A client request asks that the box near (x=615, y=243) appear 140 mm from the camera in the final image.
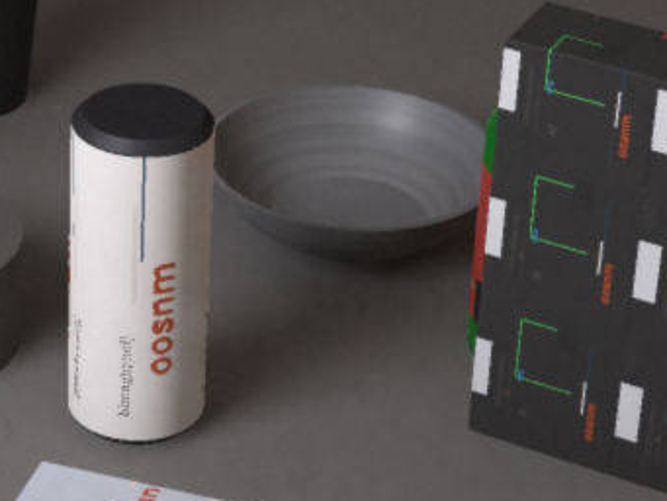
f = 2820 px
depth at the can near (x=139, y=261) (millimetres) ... 1044
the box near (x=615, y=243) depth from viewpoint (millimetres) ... 1042
